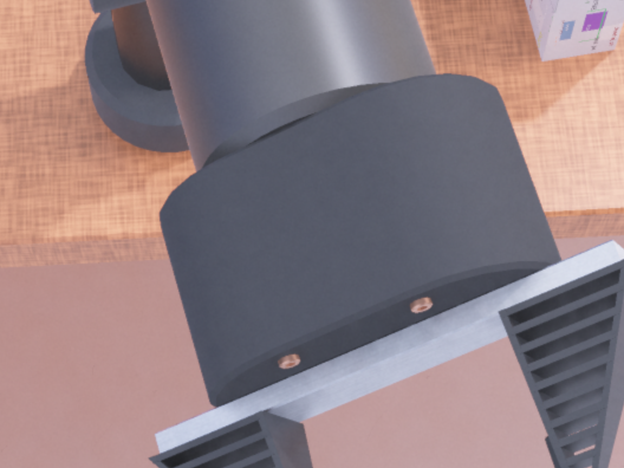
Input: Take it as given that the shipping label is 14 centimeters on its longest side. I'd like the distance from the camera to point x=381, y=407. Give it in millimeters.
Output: 1448
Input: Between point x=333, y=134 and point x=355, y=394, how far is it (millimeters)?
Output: 65
